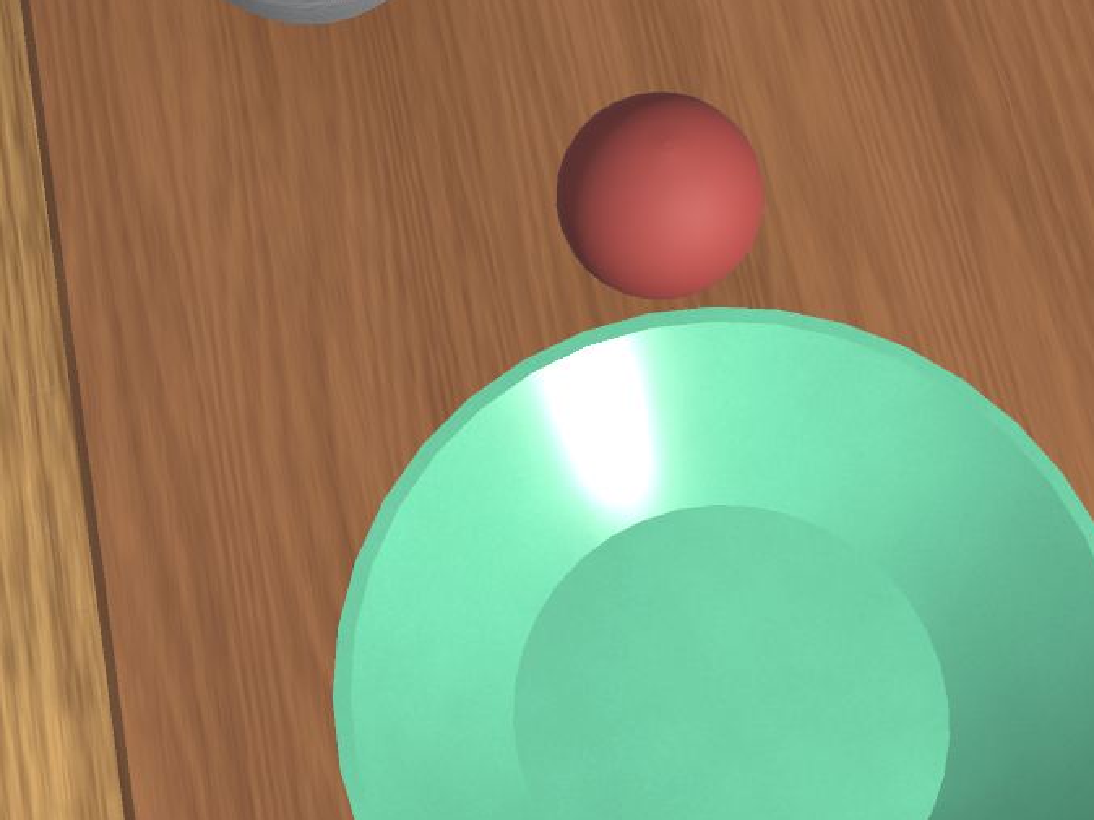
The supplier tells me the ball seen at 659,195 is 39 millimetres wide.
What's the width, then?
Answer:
No need to estimate: it's 39 millimetres.
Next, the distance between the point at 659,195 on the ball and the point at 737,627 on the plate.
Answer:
It comes to 81 millimetres.
